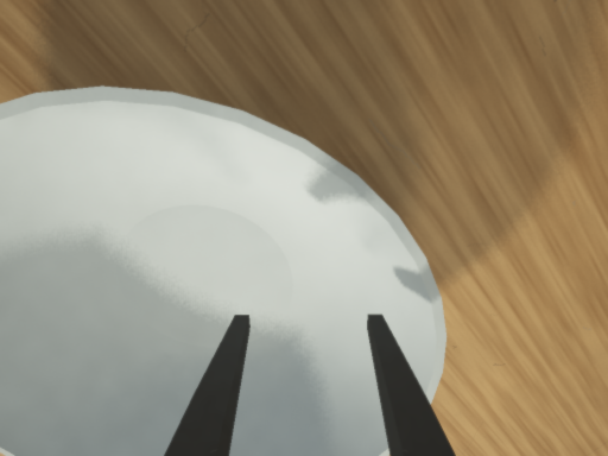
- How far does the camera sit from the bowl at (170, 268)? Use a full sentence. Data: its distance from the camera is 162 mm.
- The z-distance from the camera to the bowl at (170, 268) is 162 mm.
